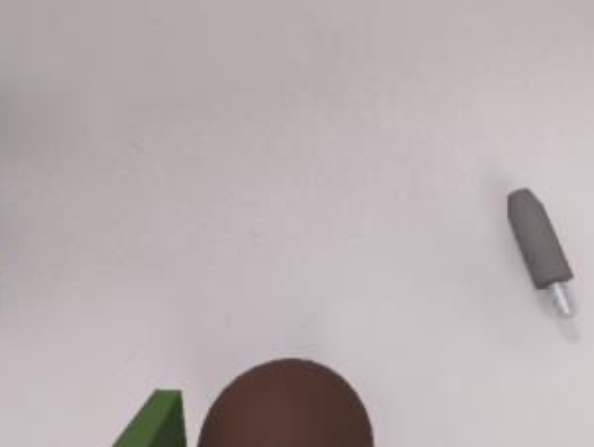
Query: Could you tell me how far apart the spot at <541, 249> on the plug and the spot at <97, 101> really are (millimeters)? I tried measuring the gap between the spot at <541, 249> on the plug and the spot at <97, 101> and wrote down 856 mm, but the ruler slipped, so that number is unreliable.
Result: 180 mm.
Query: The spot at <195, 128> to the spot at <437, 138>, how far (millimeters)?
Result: 93 mm.
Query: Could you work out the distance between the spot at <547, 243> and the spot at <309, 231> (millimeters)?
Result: 77 mm.
